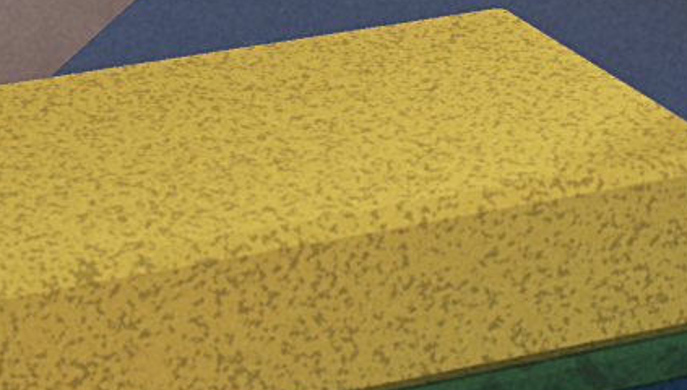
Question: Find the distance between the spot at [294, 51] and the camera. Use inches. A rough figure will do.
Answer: 17 in

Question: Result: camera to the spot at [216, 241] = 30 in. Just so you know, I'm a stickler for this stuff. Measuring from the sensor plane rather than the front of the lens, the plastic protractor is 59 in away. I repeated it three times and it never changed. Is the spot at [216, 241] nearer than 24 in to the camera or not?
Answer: no

